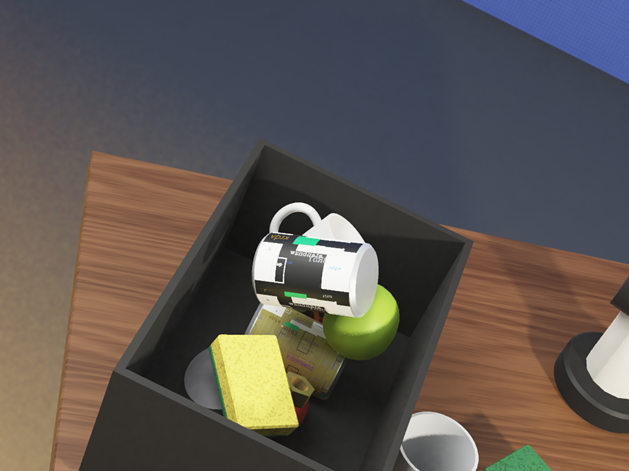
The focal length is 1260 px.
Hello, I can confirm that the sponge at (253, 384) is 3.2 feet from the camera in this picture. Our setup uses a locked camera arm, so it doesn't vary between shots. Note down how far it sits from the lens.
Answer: 3.2 feet.
